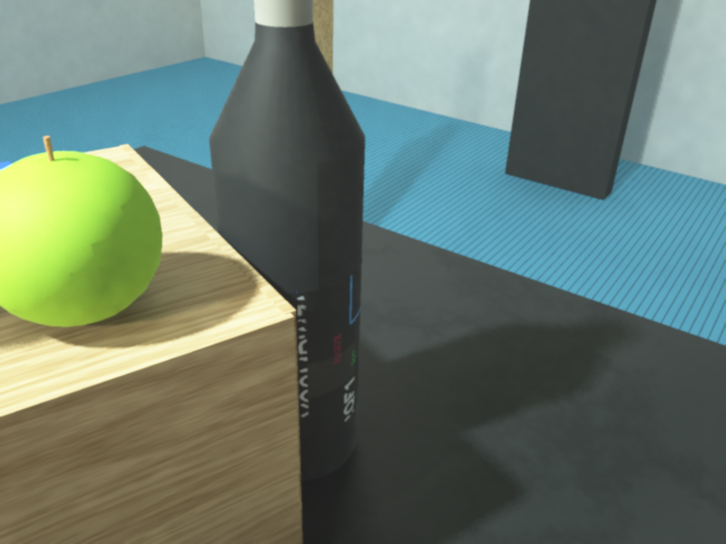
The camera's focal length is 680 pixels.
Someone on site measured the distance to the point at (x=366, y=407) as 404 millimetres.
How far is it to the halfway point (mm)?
202 millimetres

